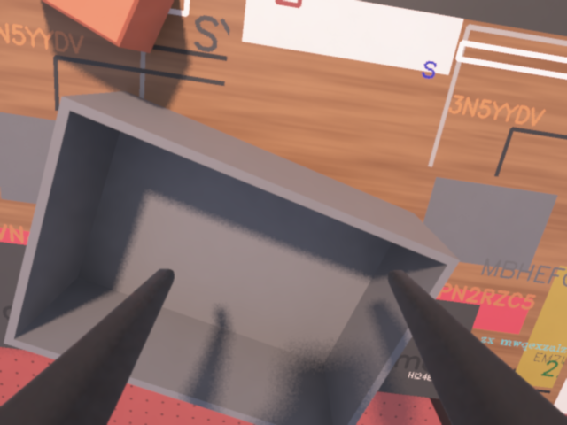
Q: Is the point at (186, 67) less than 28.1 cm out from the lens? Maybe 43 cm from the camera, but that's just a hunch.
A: yes
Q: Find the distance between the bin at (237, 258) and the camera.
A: 23.6 cm
